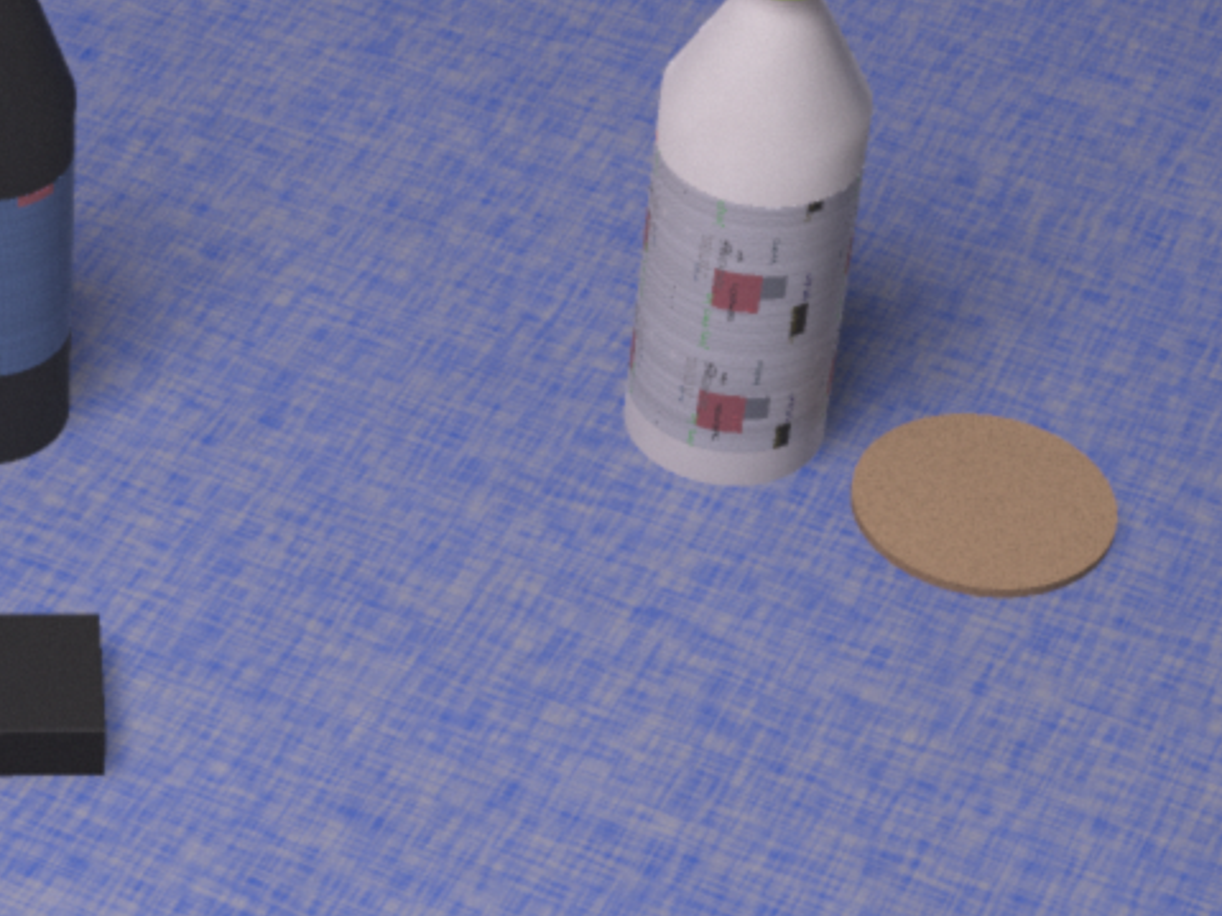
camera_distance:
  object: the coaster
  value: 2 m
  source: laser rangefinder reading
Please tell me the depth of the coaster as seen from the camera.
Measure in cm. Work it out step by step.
Distance ≈ 200.0 cm, as given
No estimate is needed, so the answer is 200.0 cm.
